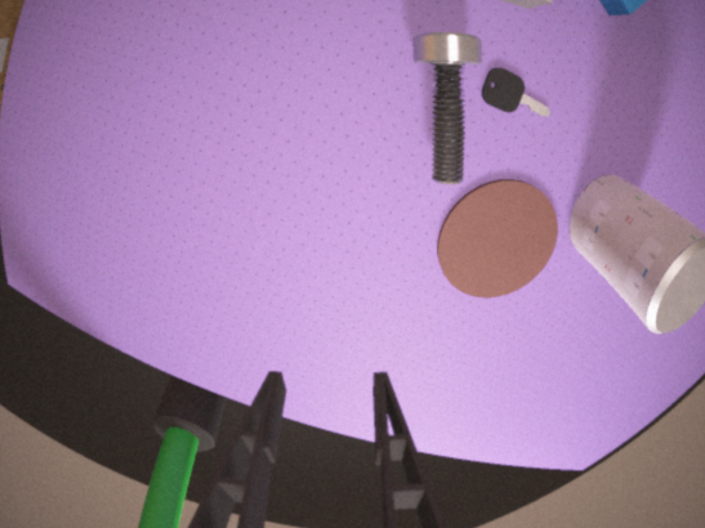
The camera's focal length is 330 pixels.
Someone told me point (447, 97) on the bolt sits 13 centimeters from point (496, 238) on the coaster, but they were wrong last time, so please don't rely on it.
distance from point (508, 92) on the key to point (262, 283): 22.4 centimeters
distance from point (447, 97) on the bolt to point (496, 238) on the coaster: 11.5 centimeters
